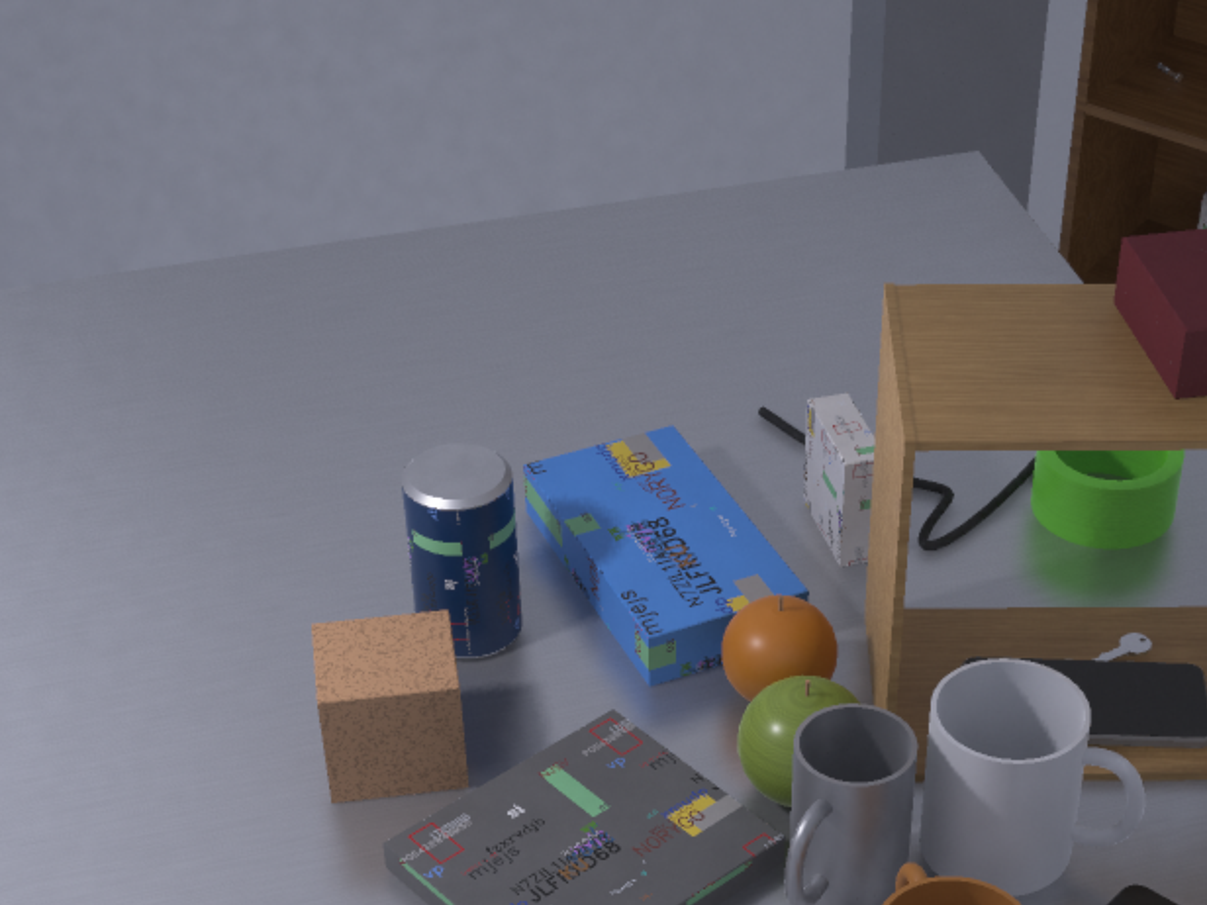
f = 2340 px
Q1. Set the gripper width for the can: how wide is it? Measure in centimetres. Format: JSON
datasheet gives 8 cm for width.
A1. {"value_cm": 8}

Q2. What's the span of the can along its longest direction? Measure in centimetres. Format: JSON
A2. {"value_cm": 17}

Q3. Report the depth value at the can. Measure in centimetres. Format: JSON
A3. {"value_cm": 177}

